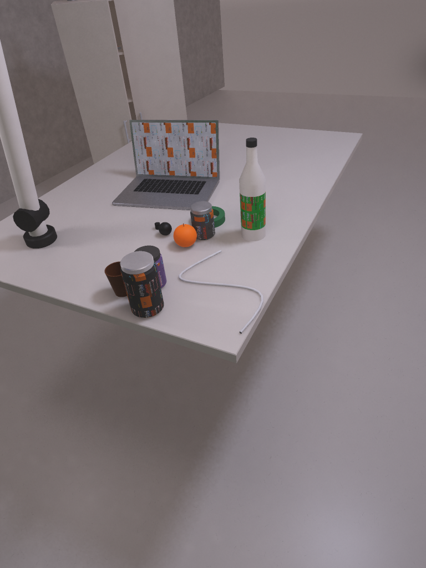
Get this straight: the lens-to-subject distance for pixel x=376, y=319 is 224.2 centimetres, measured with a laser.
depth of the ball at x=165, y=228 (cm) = 150
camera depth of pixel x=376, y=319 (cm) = 224.2
